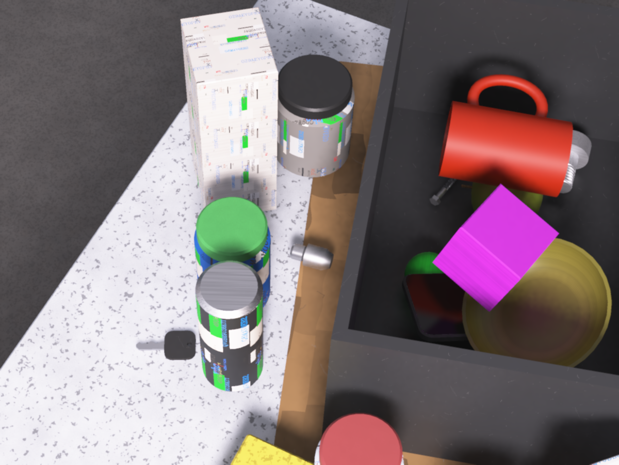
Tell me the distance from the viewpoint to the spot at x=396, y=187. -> approximately 113.9 cm
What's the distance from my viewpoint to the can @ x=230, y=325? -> approximately 91.7 cm
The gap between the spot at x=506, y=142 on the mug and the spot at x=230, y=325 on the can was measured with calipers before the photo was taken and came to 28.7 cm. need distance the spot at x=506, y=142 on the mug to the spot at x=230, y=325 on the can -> 28.7 cm
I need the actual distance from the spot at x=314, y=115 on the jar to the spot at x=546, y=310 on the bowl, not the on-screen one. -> approximately 27.2 cm
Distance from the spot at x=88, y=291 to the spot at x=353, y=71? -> approximately 36.7 cm
